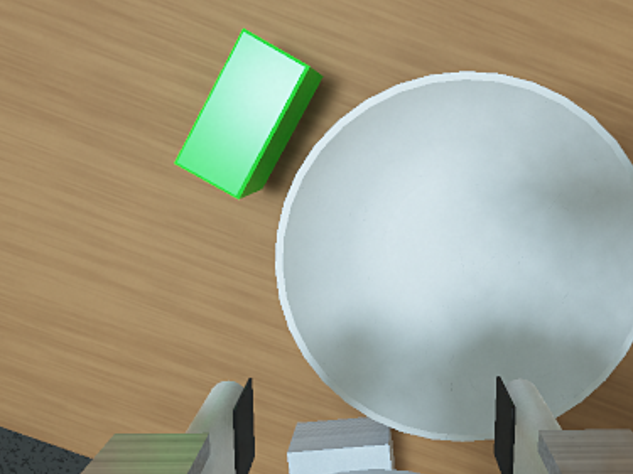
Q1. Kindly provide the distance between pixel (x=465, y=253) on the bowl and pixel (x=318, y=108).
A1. 10 centimeters.

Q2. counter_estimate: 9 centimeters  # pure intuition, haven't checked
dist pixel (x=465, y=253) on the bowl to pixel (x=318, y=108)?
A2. 10 centimeters.

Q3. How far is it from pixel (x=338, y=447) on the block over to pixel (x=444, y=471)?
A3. 6.5 centimeters.

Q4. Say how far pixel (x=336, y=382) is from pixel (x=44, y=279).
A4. 16.2 centimeters.

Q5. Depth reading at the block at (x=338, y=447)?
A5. 25.2 centimeters.

